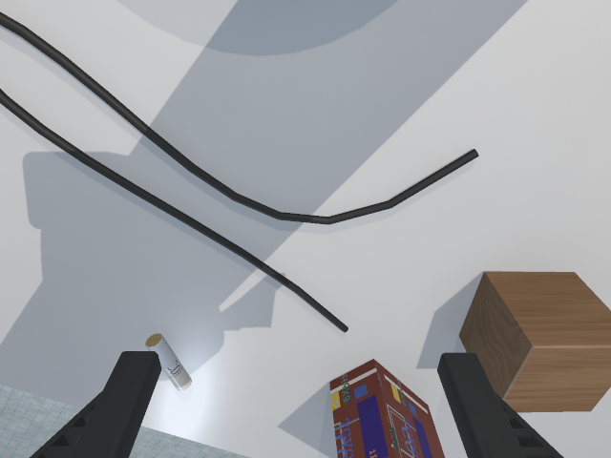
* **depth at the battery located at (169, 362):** 233 millimetres
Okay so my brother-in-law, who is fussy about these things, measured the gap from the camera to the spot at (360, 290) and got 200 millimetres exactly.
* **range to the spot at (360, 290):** 200 millimetres
